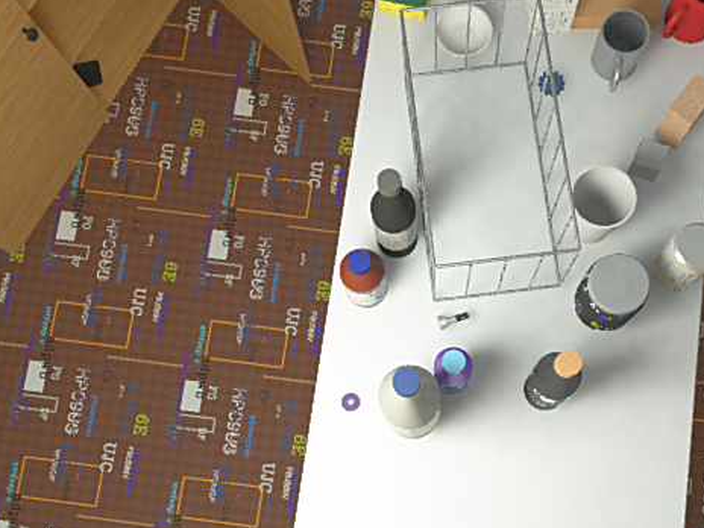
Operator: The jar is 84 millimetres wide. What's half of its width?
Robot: 42 millimetres
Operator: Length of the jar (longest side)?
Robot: roughly 118 millimetres
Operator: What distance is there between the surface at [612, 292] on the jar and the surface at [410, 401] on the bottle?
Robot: roughly 338 millimetres
